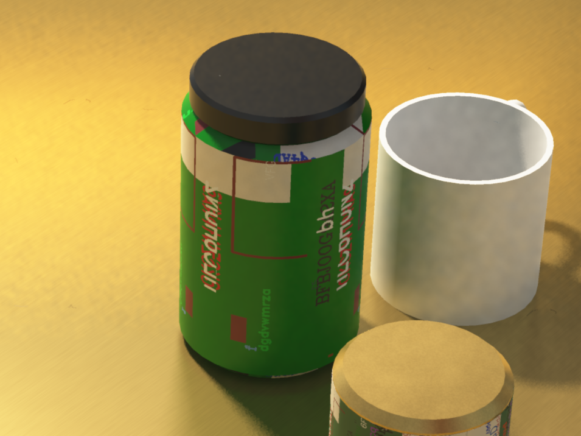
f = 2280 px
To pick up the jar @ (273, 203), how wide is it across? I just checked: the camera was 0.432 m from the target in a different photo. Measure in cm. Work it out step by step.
Distance ≈ 107.5 cm
Endpoints: (180, 203), (365, 207)
Apparent size = √((365 − 180)² + (207 − 203)²) = 185 px
Real size = distance × apparent size / focal length = 107.5 × 185 / 2280 = 8.7 cm
